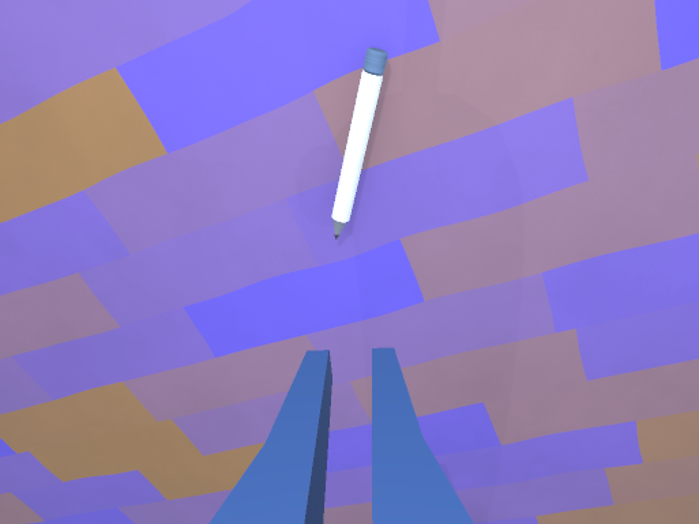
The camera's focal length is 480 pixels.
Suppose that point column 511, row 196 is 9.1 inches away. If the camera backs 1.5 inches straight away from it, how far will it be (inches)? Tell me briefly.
It works out to 10.6 inches.
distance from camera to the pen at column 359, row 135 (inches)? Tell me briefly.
It's 8.6 inches away.
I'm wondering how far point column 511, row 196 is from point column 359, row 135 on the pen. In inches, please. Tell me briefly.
It comes to 3.1 inches.
